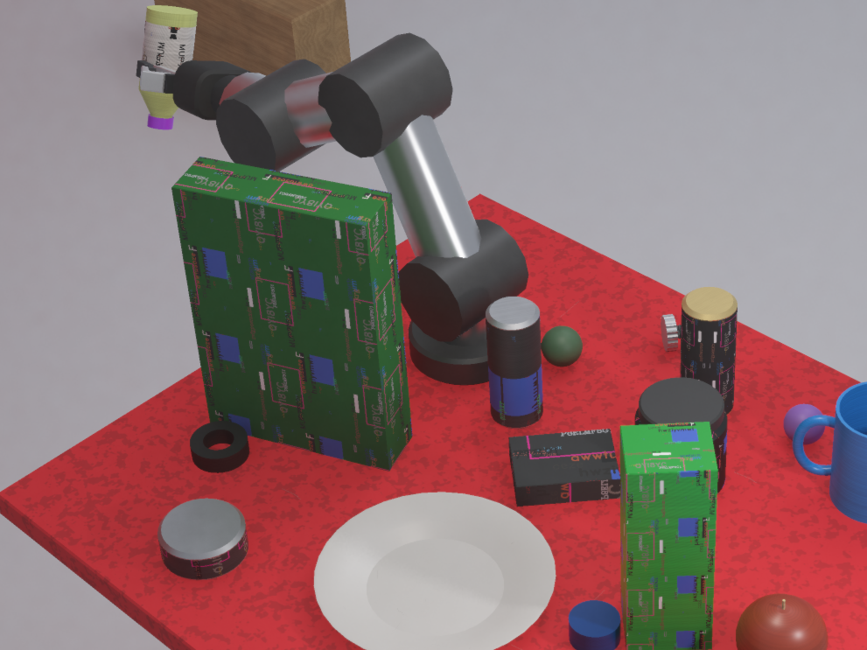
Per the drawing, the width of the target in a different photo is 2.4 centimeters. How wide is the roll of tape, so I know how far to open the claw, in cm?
6
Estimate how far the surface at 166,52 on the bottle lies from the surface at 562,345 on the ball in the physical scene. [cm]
57
